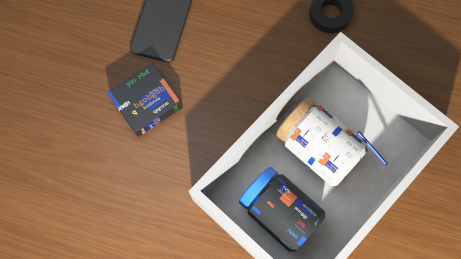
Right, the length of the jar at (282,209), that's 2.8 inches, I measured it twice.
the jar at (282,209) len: 2.8 inches
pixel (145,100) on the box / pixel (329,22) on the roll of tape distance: 8.4 inches
